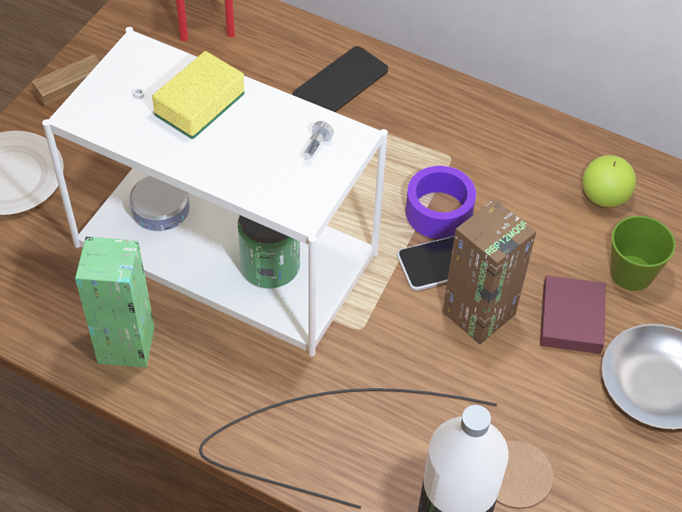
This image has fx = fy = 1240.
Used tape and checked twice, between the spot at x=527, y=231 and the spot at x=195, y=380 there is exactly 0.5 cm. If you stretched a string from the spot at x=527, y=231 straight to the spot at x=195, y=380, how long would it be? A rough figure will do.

It looks closer to 0.5 m, so I'd double-check that 0.5 cm.

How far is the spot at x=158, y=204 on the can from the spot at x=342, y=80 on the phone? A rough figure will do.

0.4 m.

